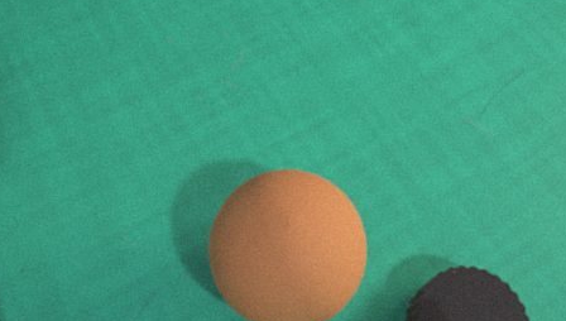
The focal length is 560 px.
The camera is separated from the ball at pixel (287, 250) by 12.4 centimetres.
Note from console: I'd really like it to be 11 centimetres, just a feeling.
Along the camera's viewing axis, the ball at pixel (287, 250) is 12.4 centimetres out.
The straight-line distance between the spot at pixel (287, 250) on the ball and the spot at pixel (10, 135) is 10.4 centimetres.
